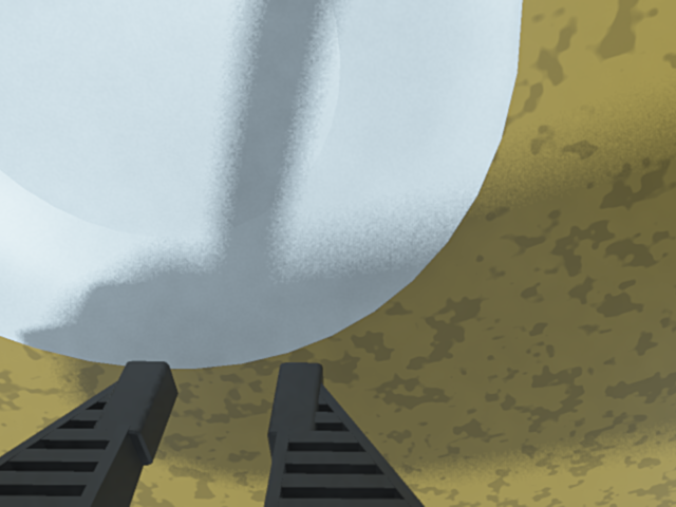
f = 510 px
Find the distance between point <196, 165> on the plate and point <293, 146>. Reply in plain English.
The direct distance between point <196, 165> on the plate and point <293, 146> works out to 2.4cm.
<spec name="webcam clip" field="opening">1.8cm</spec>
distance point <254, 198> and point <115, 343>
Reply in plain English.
A string stretched from point <254, 198> to point <115, 343> would measure 5.6cm.
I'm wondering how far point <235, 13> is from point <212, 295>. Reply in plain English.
From point <212, 295> to point <235, 13> it is 7.1cm.
